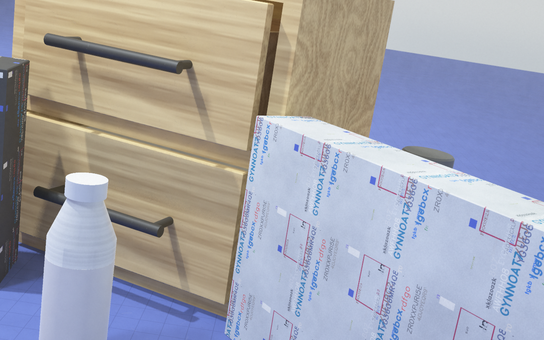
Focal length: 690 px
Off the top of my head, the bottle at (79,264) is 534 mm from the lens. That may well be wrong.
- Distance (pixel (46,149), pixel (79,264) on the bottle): 233 mm
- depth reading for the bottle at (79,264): 493 mm
